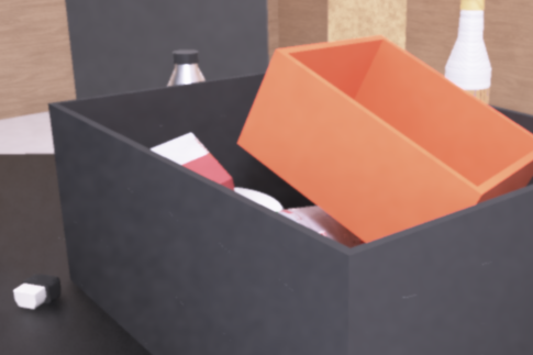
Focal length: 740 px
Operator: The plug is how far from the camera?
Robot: 25.3 in.
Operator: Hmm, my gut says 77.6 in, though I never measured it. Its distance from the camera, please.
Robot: 25.3 in.
